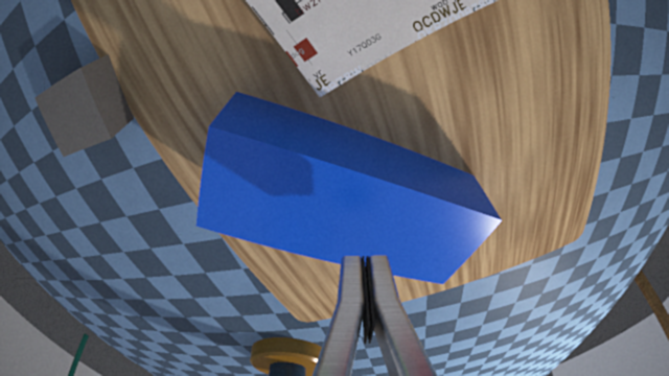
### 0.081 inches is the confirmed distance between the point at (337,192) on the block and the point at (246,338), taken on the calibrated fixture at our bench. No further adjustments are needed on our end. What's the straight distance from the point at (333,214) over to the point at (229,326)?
~9.2 inches

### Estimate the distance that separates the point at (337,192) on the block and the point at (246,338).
Roughly 10.5 inches. The 0.081 inches figure must have the wrong number or unit.

